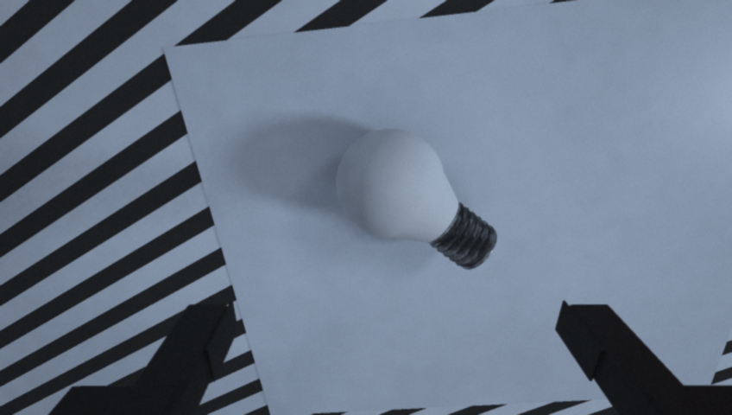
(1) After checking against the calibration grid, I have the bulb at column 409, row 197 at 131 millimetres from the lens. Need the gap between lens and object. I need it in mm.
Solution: 131 mm
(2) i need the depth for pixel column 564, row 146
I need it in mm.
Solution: 166 mm
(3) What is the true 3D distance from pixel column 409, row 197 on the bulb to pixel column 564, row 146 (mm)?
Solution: 87 mm
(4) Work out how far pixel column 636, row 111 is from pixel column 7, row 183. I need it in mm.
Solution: 303 mm
